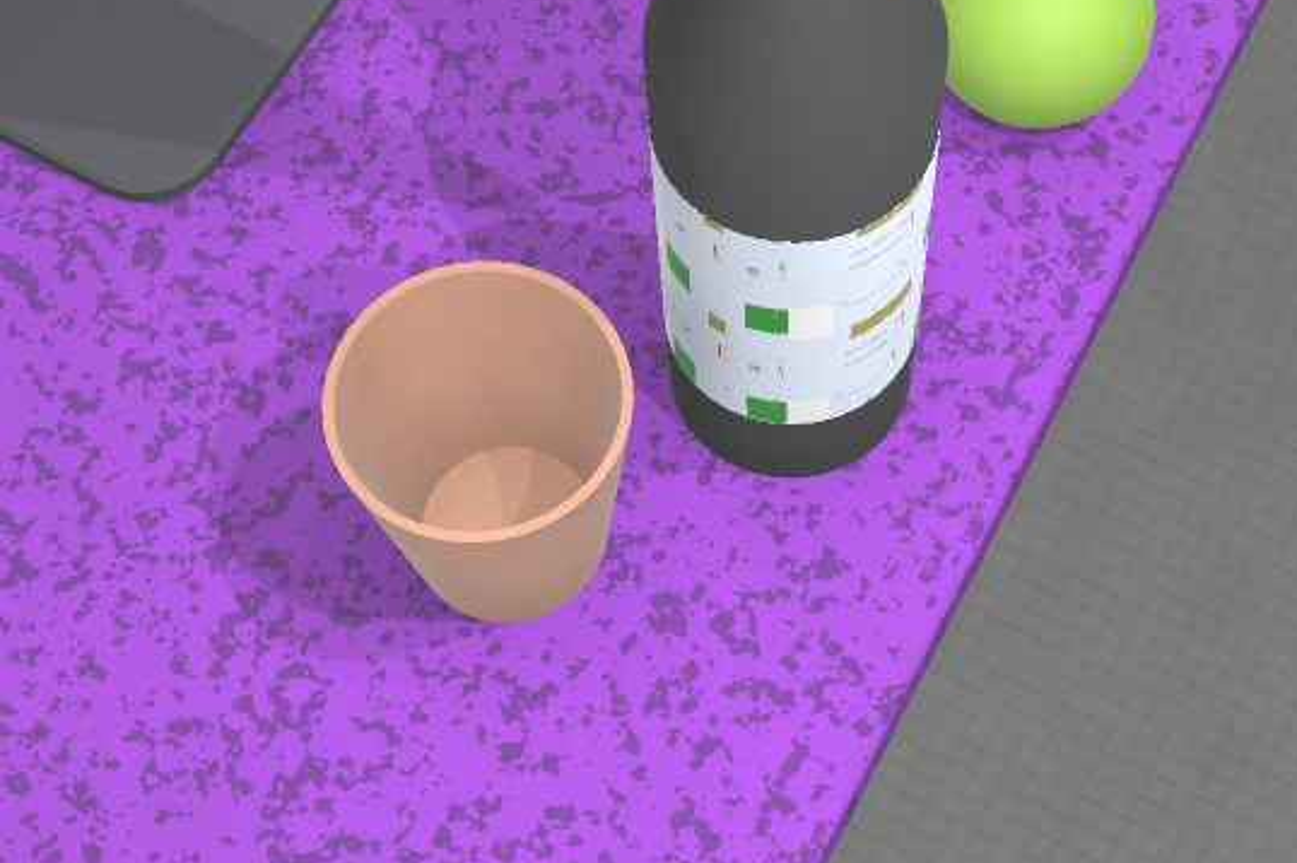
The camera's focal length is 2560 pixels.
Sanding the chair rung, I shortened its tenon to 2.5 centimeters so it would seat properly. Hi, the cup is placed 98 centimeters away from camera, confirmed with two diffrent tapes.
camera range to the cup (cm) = 98
